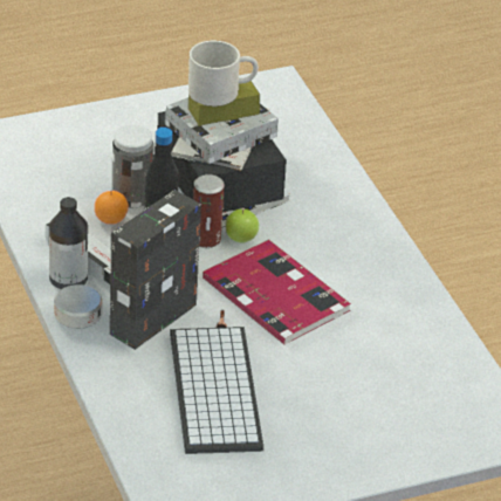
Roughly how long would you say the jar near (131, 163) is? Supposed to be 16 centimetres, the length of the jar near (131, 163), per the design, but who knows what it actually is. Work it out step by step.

Distance from the camera ≈ 431.8 cm
Opposite edges: (130, 207), (133, 124)
Size in the image = sqrt((133 - 130)^2 + (207 - 124)^2) = 83 px
Focal length ≈ 2350 px
Physical size = distance from the camera * size in the image / focal length = 431.8 * 83 / 2350 = 15.3 cm
